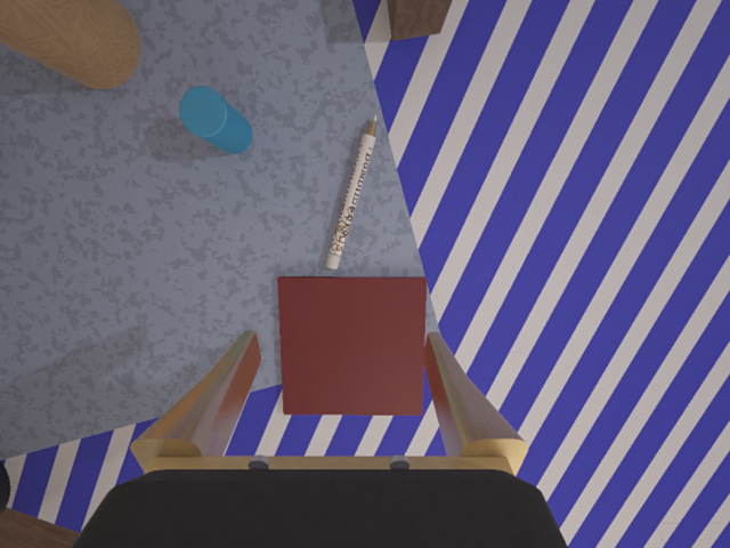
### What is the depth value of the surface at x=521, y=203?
about 8.2 inches

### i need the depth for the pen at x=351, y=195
about 7.8 inches

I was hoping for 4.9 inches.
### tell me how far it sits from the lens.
about 7.8 inches

